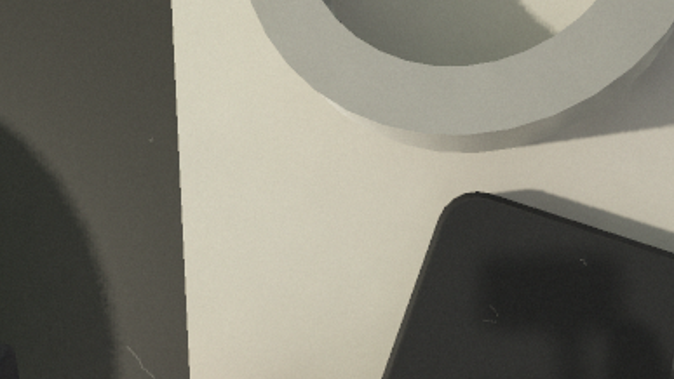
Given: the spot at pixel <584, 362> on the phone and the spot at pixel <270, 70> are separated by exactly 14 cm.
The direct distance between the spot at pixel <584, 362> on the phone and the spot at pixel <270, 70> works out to 14 cm.
